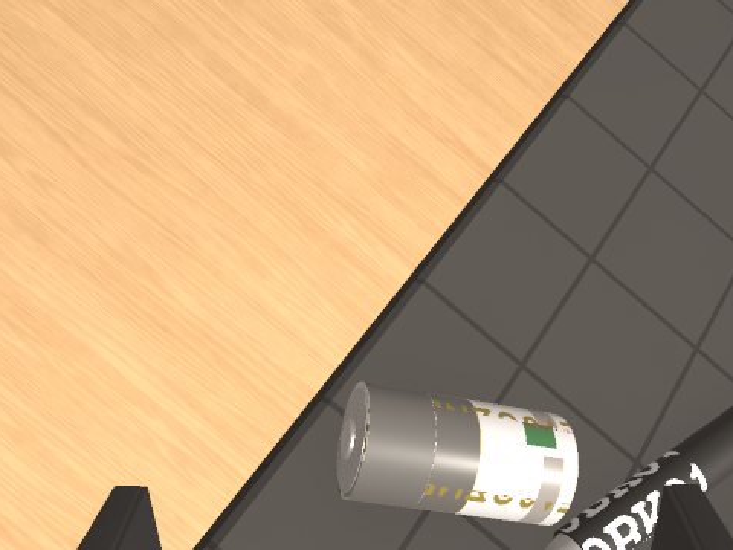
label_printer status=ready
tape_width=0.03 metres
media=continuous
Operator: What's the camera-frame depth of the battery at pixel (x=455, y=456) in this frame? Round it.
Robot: Estimated at 0.15 metres.
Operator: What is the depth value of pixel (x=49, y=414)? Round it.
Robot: It's about 0.8 metres away.
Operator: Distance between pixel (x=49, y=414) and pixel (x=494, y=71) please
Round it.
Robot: Around 0.81 metres, point to point.
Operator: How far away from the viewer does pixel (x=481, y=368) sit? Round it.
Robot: About 0.18 metres from the camera.
